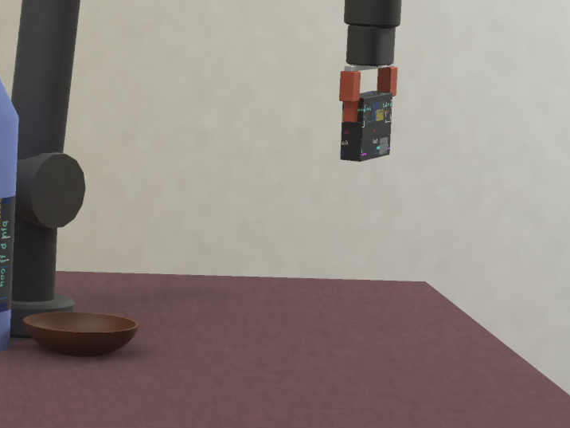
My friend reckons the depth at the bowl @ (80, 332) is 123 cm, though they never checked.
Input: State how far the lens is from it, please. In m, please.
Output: 2.72 m
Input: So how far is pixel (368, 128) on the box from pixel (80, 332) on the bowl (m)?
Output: 0.63 m
